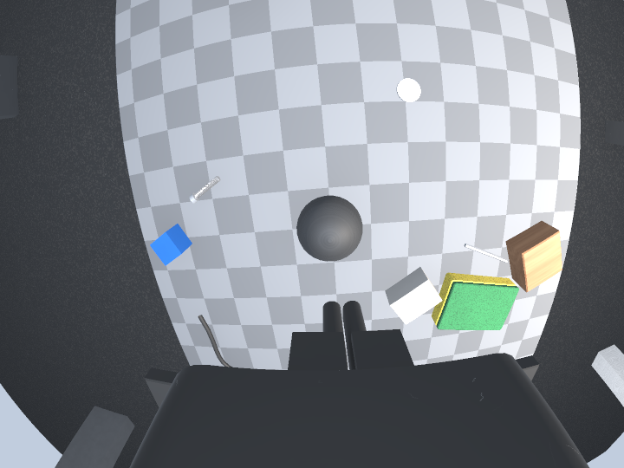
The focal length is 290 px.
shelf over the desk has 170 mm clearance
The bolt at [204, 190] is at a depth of 265 mm.
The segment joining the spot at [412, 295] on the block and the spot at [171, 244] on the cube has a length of 243 mm.
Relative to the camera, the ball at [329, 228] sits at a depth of 222 mm.
